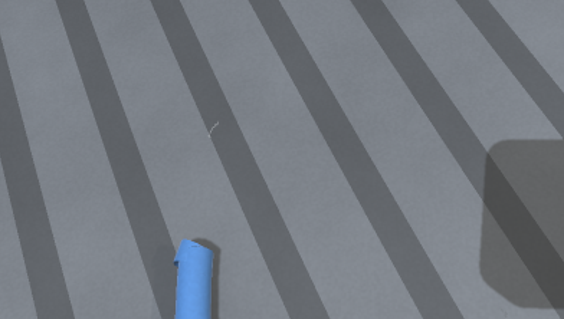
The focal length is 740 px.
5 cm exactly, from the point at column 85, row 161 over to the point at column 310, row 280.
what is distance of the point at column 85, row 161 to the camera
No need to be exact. approx. 14 cm
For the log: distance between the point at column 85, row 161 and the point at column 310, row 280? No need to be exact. 5 cm
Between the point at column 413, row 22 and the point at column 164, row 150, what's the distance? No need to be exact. approx. 5 cm
